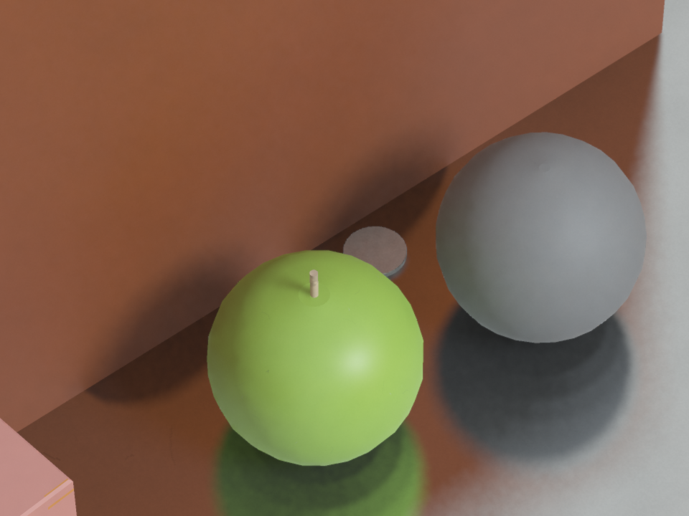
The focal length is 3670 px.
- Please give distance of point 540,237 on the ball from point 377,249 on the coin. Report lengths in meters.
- 0.087 m
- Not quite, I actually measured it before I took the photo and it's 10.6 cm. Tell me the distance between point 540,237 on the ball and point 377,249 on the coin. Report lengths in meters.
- 0.106 m
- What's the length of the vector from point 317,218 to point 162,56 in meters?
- 0.157 m
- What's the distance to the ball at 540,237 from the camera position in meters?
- 1.368 m
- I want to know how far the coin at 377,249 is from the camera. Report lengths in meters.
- 1.455 m
